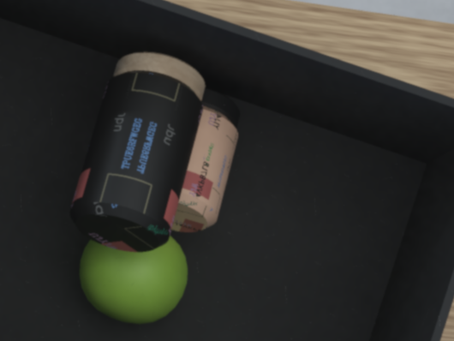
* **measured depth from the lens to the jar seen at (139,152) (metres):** 1.135
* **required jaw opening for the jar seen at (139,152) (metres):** 0.07
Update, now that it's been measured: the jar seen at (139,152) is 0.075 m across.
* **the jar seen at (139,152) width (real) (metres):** 0.075
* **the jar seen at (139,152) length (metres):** 0.151
